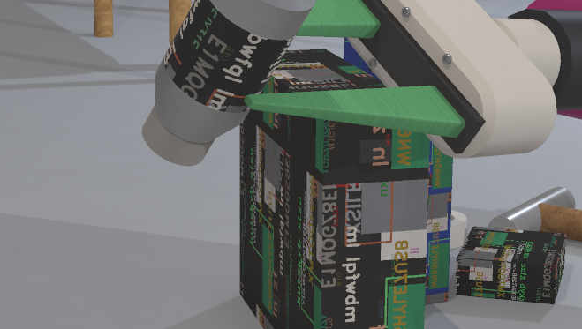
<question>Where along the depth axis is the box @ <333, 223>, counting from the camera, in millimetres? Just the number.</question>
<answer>770</answer>
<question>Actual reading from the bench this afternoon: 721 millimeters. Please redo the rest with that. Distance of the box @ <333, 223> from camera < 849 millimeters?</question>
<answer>yes</answer>
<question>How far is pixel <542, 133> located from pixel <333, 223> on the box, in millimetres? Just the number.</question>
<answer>136</answer>
